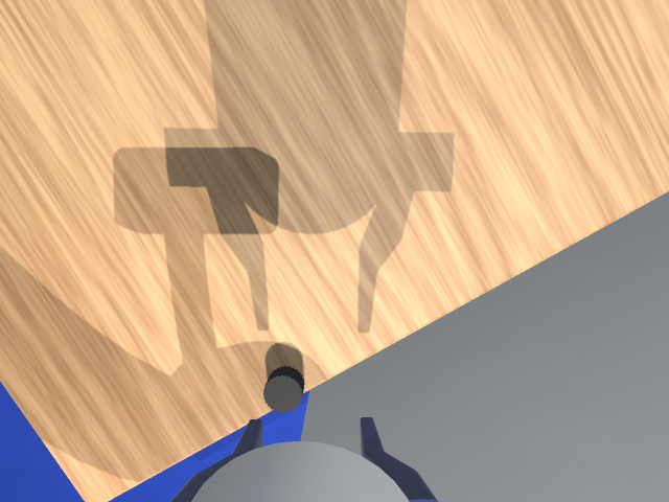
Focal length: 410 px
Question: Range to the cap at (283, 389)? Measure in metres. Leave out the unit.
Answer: 0.188

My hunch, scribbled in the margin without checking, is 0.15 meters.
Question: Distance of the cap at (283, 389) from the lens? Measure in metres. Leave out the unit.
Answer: 0.188

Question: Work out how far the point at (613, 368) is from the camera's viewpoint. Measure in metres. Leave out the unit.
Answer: 0.347

